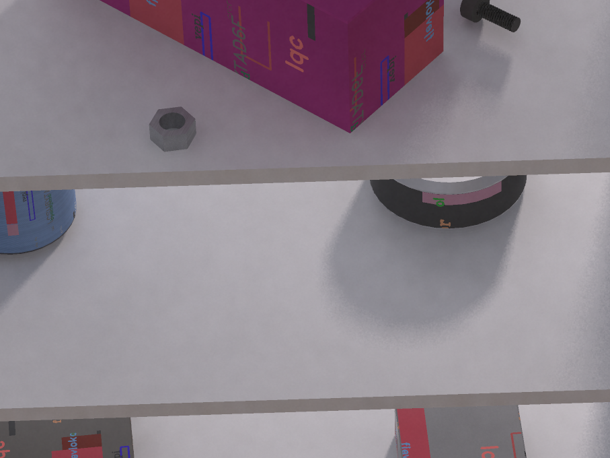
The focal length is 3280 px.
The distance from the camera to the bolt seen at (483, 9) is 5 feet.
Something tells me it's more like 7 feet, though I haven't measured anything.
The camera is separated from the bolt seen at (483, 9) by 5 feet.
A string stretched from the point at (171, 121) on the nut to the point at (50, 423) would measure 1 foot.
